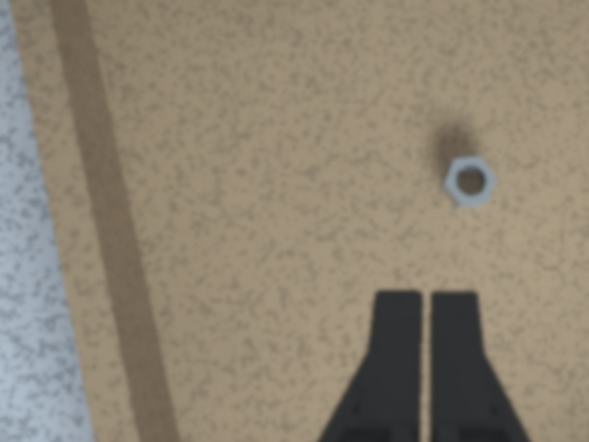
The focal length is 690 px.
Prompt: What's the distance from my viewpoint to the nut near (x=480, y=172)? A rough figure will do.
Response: 18 cm

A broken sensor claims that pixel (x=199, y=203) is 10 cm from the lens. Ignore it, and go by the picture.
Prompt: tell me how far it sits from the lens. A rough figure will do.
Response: 19 cm

